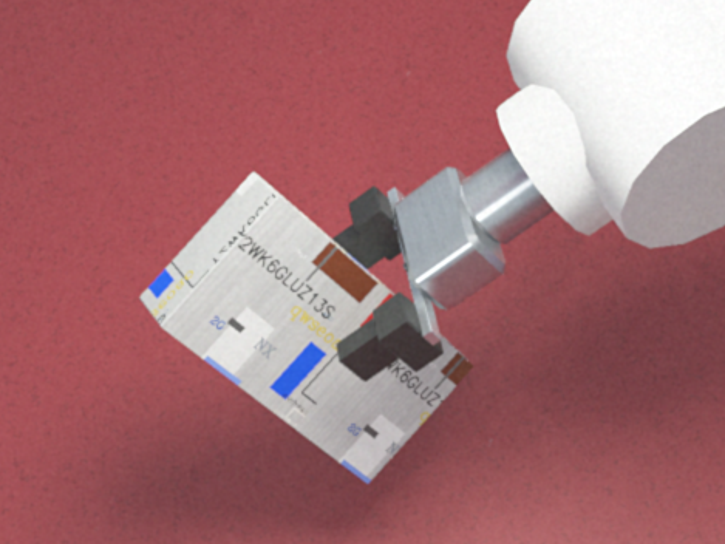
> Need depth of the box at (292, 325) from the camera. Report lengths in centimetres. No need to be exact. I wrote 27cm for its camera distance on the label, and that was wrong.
98cm
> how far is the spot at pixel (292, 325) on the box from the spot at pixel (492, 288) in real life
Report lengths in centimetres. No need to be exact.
24cm
